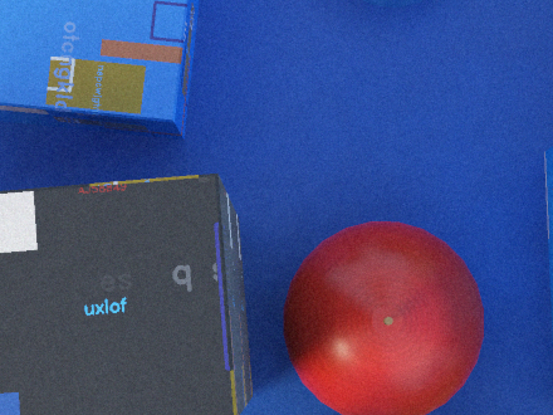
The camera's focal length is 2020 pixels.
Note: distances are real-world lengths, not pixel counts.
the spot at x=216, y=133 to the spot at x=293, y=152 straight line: 2.8 cm
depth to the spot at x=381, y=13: 71.5 cm
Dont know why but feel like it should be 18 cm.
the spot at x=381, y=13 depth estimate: 71.5 cm
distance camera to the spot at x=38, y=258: 51.3 cm
